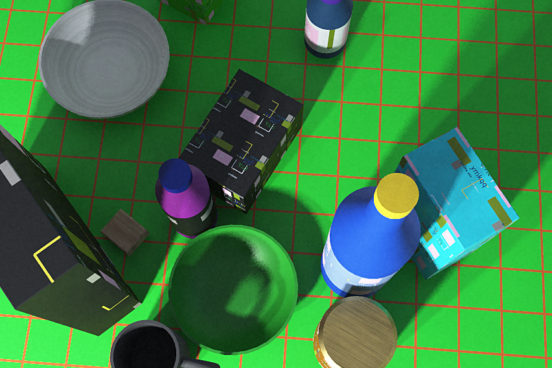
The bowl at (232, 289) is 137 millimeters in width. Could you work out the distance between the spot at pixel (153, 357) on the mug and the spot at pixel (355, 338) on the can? 232 millimeters.
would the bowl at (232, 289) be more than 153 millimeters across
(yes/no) No.
